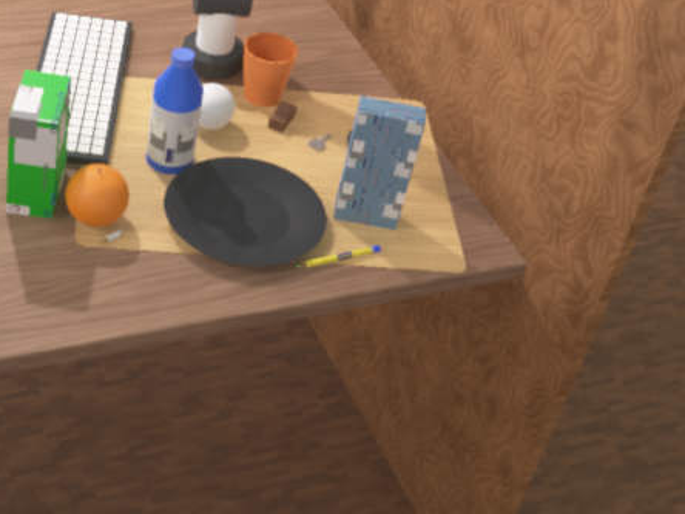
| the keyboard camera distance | 195 cm |
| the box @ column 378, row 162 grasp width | 9 cm |
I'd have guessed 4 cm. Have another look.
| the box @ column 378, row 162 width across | 9 cm |
